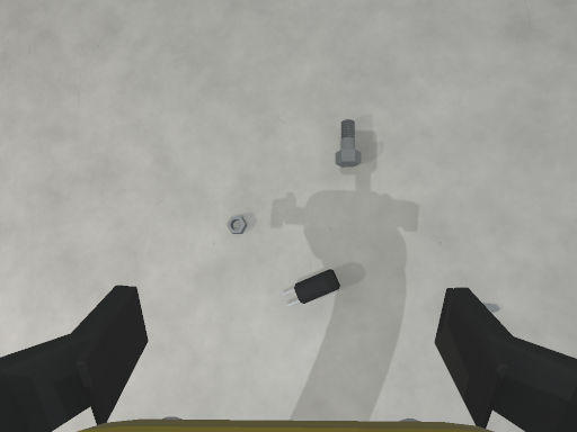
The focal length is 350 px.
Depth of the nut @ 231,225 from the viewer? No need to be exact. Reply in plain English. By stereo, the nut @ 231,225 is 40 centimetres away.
Using the given value, 40 centimetres.
